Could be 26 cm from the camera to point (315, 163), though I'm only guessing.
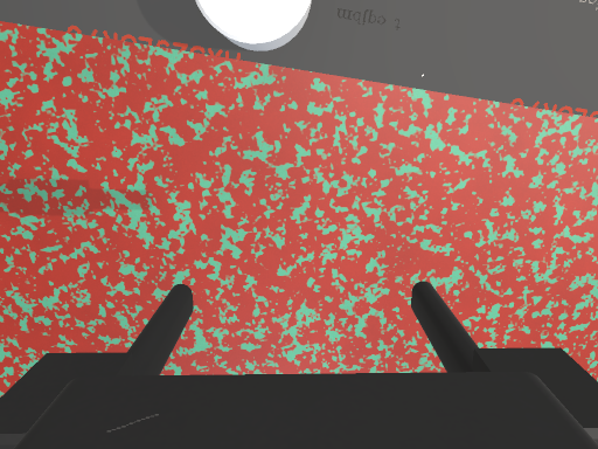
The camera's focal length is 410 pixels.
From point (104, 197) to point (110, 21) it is 9 cm.
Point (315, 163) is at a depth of 22 cm.
